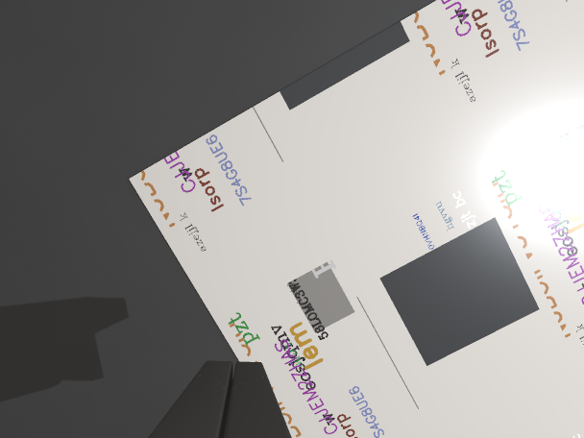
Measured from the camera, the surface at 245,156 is 7.1 inches away.
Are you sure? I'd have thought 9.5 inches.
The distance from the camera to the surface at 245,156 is 7.1 inches.
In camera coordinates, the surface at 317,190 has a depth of 7.2 inches.
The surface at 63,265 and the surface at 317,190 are 4.4 inches apart.
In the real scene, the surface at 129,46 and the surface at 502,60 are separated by 5.8 inches, point to point.
